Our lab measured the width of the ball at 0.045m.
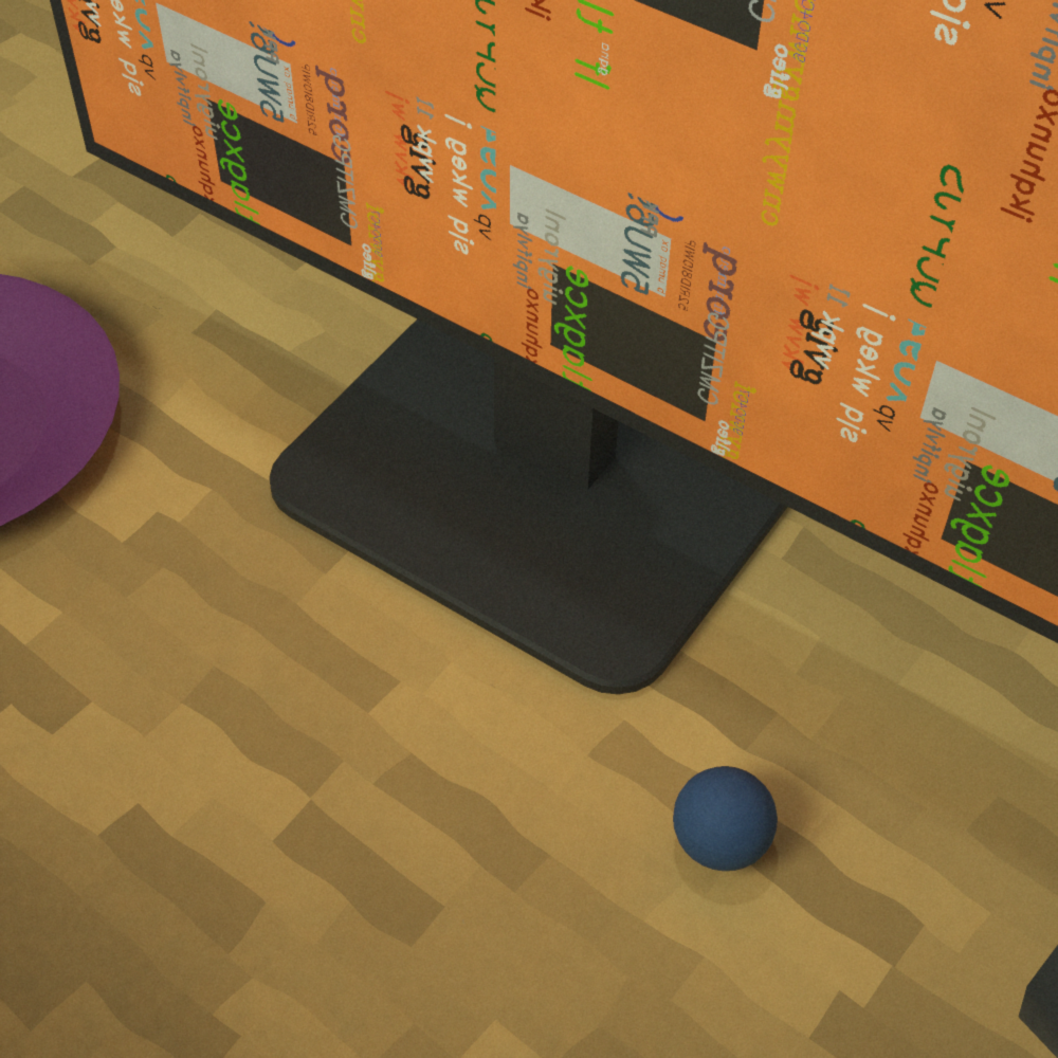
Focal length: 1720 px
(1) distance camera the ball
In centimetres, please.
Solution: 74.1 cm
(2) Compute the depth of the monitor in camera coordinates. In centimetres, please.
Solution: 74.3 cm
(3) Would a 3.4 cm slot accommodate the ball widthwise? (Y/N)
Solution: N
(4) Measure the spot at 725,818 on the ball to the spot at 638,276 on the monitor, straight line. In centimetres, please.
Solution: 23.7 cm
